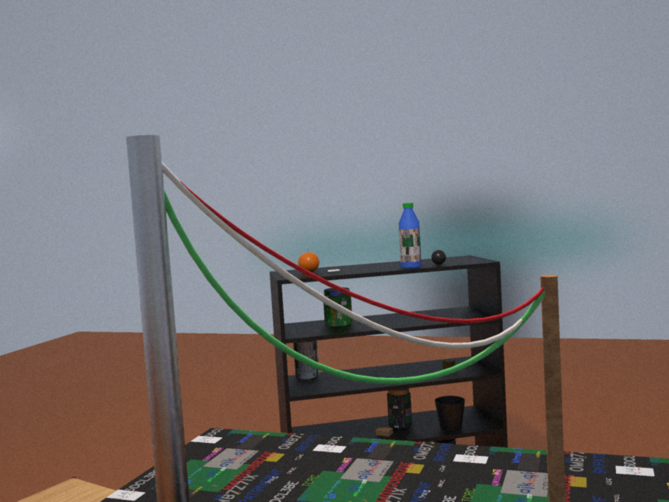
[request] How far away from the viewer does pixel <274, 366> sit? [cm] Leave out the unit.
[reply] 435.3
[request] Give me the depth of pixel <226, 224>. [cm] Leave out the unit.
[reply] 43.8
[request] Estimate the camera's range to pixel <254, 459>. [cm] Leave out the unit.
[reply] 98.8
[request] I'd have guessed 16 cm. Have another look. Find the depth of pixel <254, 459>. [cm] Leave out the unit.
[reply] 98.8
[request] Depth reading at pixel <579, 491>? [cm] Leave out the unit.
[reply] 82.8
